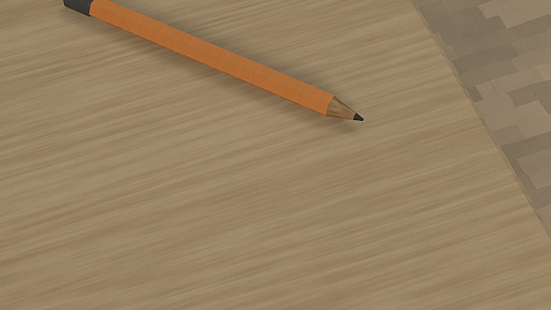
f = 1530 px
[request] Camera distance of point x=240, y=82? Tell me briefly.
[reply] About 48.8 cm from the camera.
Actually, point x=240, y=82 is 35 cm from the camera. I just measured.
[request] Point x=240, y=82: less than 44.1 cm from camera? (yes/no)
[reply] Yes.
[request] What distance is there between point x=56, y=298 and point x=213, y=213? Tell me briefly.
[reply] Straight line: 3.8 cm.
